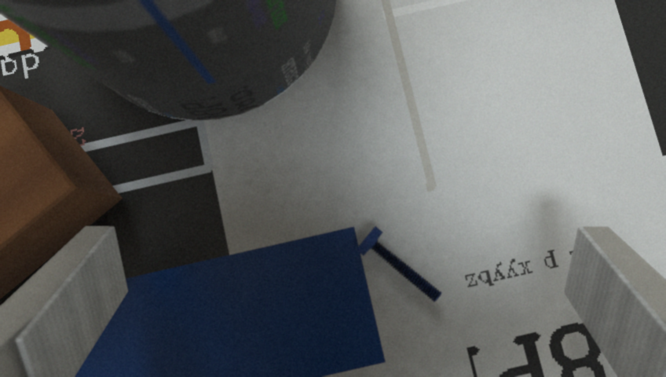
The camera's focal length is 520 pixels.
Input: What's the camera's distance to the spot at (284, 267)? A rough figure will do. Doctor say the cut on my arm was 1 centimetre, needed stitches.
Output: 12 centimetres, roughly.
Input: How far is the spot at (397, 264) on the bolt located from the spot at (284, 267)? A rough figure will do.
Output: About 3 centimetres.
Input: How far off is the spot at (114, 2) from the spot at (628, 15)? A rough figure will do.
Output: They're about 12 centimetres apart.
